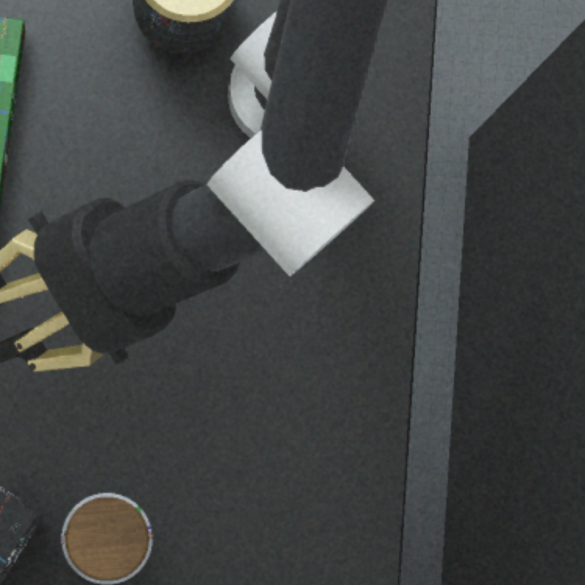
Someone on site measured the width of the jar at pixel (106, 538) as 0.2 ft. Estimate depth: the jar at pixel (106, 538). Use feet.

The depth is 4.9 ft.

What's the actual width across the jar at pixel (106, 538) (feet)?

0.2 ft

